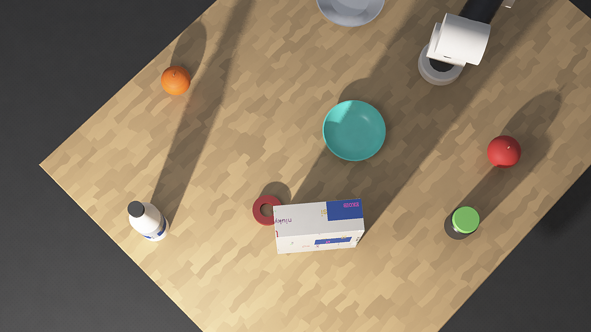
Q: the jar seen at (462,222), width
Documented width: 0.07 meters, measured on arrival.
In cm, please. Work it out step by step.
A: Actual span ≈ 7.0 cm (from the question)
So the width is 7.0 cm.
